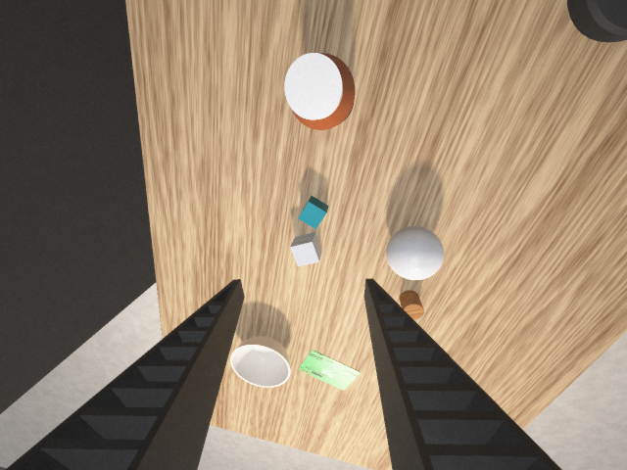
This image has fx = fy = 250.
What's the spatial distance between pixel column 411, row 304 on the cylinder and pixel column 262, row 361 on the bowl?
0.258 m

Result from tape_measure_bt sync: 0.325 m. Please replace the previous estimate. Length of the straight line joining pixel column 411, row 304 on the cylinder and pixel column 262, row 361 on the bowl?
0.325 m

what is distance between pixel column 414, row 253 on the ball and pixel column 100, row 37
0.904 m

